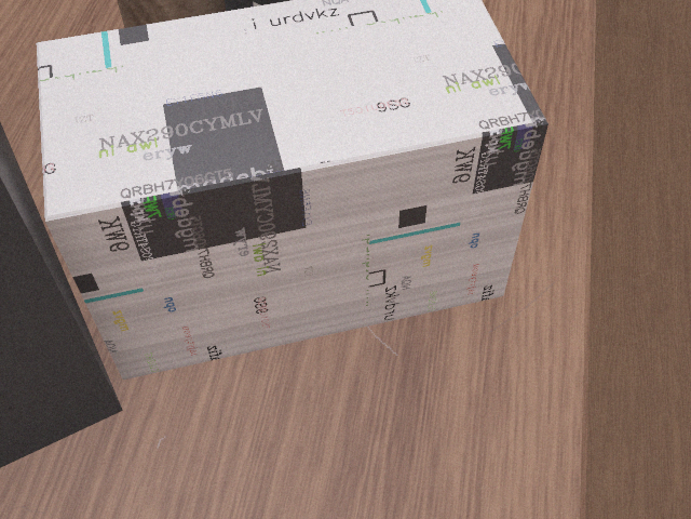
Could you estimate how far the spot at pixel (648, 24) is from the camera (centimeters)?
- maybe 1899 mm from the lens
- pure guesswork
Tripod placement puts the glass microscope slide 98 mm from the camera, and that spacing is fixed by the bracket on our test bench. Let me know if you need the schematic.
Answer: 154.7
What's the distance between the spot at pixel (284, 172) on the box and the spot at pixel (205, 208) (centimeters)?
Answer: 2.1
